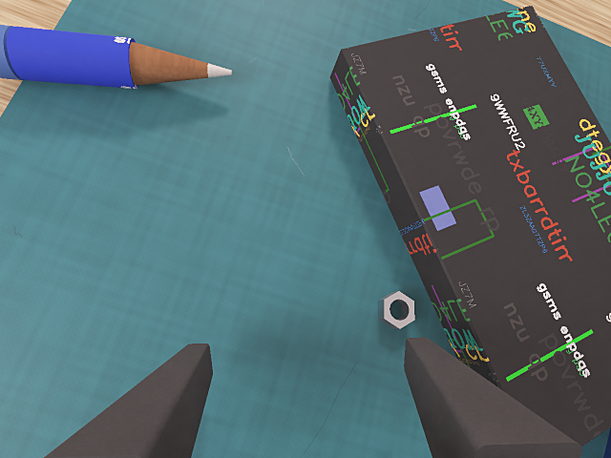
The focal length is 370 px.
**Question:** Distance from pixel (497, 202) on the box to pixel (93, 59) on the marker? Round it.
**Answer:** ~17 cm

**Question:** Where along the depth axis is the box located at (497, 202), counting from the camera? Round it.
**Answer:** ~15 cm

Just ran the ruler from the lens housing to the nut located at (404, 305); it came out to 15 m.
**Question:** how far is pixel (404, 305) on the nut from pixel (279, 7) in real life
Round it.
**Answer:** ~15 cm

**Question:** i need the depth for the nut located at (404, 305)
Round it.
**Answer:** That 15 m doesn't fit this picture. I'd estimate 15 cm.

